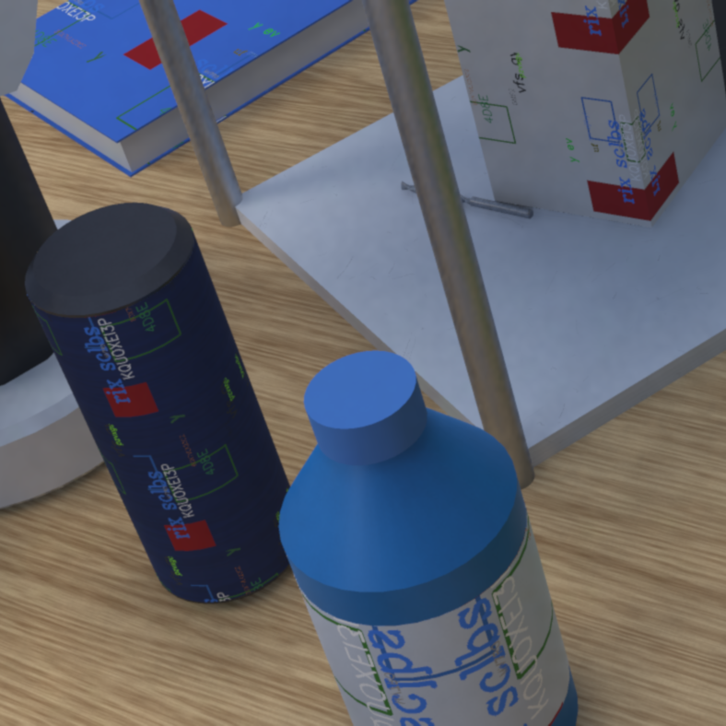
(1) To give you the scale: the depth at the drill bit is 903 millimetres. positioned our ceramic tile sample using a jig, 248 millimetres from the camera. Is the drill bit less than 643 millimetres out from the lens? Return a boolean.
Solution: False
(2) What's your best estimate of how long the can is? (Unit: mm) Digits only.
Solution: 164
